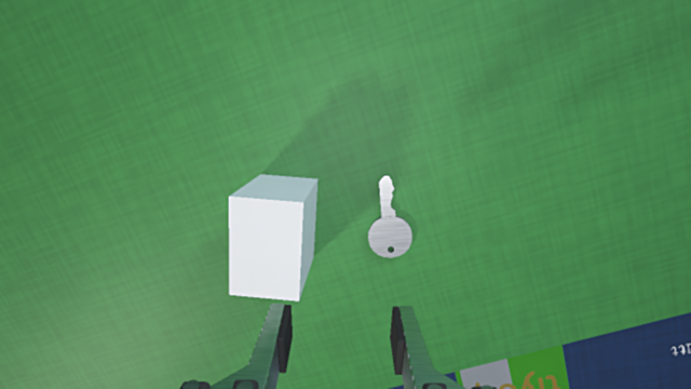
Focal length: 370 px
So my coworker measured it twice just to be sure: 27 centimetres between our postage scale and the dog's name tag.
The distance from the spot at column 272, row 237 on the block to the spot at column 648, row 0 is 21.9 centimetres.
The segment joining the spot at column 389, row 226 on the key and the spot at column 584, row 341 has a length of 14.6 centimetres.
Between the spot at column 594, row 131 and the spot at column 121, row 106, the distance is 26.4 centimetres.
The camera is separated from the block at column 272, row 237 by 17 centimetres.
